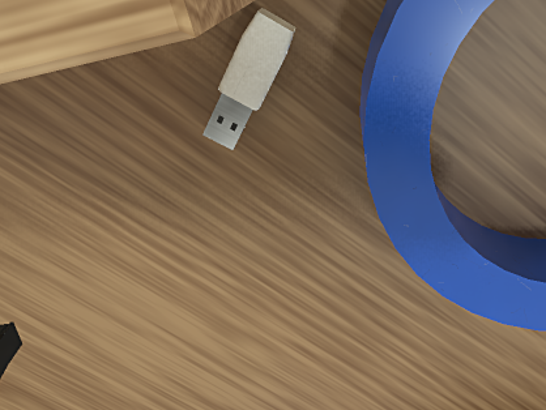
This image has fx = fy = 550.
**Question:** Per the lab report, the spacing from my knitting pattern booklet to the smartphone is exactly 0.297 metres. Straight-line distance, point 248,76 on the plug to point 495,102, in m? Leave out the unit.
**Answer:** 0.061

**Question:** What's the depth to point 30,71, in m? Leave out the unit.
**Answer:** 0.075

